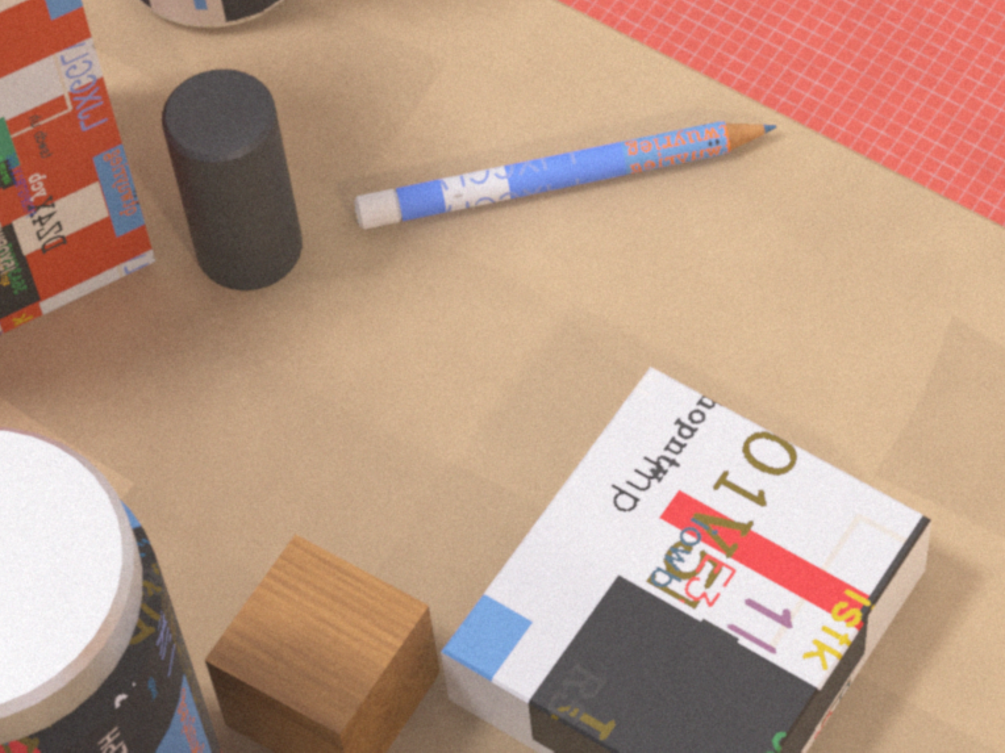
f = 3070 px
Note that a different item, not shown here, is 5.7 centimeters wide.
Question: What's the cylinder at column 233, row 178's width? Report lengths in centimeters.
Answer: 2.7 centimeters

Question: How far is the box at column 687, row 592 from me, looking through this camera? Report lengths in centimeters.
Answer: 71.1 centimeters

